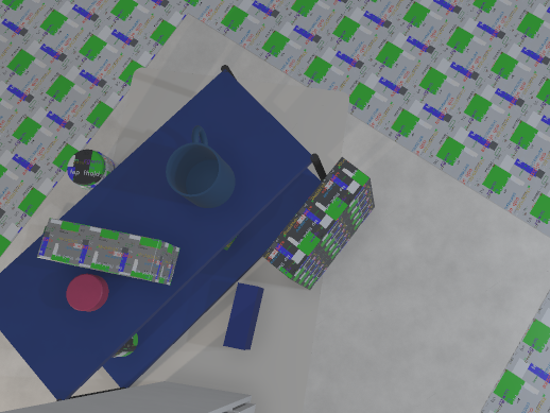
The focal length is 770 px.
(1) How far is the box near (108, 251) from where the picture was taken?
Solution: About 1.059 m.
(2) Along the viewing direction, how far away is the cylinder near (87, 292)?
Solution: About 1.121 m.
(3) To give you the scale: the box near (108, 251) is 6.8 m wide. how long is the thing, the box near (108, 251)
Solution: About 0.182 m.
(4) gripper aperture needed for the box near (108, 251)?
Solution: Roughly 0.054 m. The 6.8 m figure must have the wrong number or unit.
